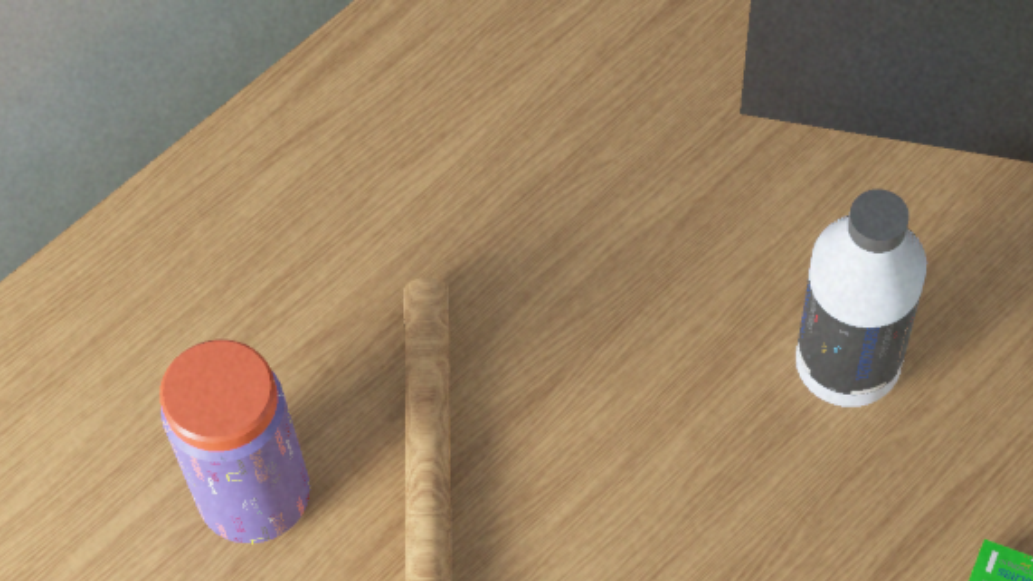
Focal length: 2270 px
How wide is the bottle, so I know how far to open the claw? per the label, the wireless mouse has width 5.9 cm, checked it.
Around 5.9 cm.
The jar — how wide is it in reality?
Around 6 cm.
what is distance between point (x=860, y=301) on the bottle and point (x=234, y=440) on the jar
Around 32.6 cm.
